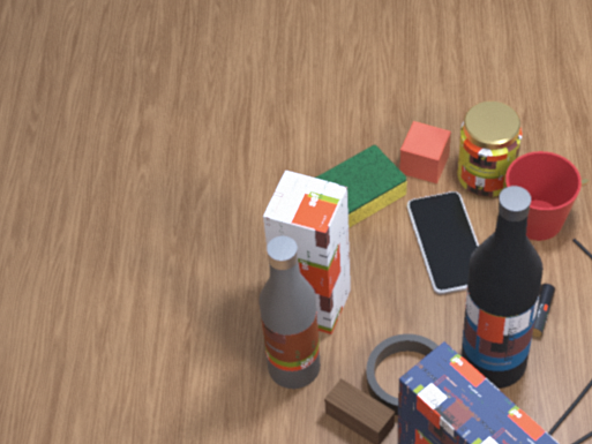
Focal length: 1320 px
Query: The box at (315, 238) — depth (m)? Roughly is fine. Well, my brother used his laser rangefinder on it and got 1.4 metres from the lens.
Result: 1.4 metres
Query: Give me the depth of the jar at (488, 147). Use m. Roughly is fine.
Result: about 1.6 metres
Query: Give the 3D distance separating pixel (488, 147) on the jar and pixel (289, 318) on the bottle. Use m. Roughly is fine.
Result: about 0.4 metres
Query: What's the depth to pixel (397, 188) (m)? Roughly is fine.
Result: about 1.6 metres
